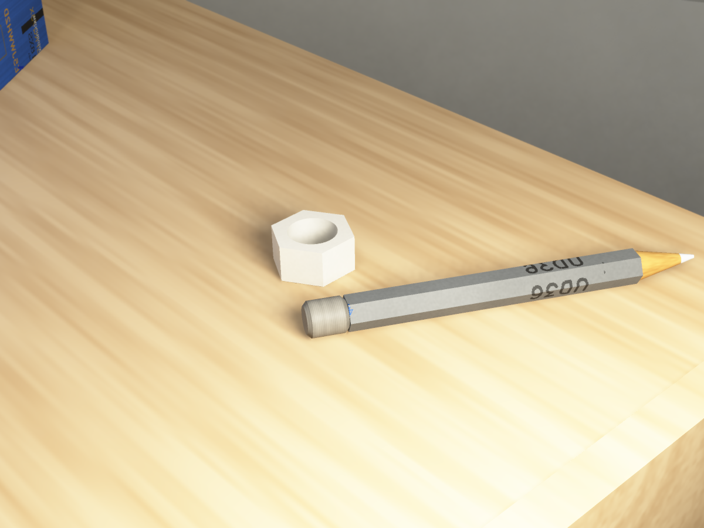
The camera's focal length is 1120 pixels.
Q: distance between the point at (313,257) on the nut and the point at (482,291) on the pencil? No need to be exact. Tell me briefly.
roughly 4 centimeters

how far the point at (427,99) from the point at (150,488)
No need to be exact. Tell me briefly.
72 centimeters or so.

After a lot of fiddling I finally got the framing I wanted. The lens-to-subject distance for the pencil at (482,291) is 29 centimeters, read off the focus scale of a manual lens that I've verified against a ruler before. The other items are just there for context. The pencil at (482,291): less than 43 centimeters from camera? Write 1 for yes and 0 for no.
1

